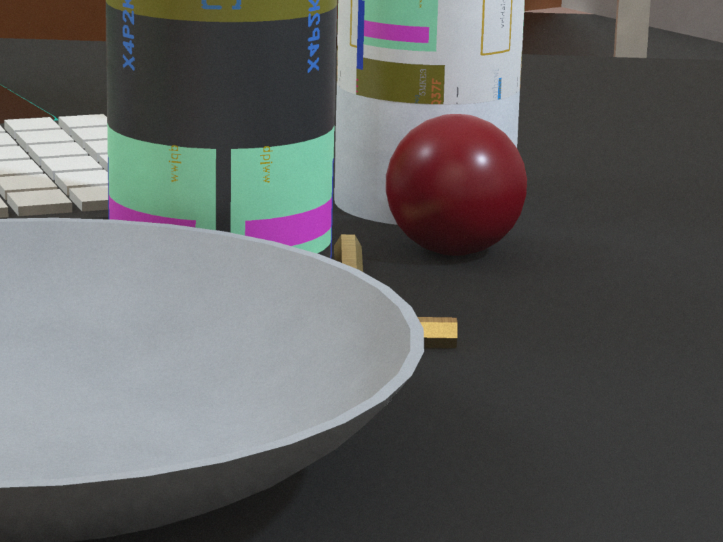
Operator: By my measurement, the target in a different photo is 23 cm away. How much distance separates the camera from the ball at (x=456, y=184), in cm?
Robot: 58.9
